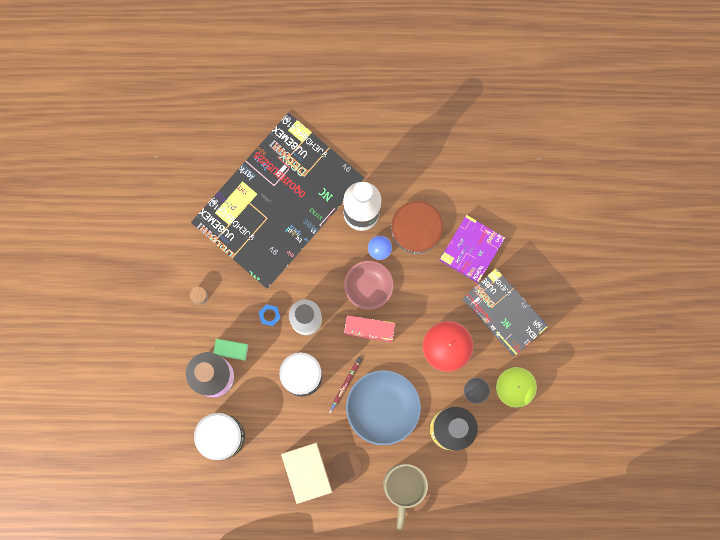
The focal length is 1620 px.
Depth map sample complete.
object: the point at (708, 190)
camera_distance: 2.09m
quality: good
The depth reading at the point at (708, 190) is 2.09m.
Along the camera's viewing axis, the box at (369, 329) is 2.01m out.
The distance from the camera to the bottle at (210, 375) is 1.91m.
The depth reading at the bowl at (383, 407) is 2.05m.
